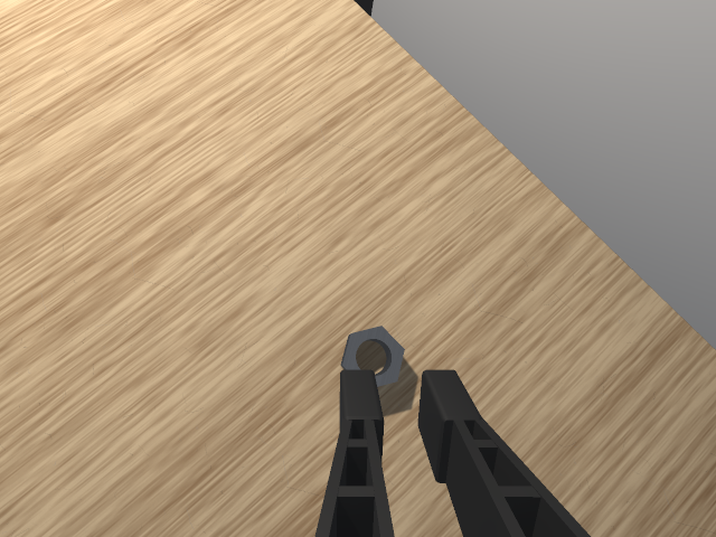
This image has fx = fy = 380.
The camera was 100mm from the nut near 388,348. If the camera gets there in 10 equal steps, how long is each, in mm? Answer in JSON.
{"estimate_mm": 10}
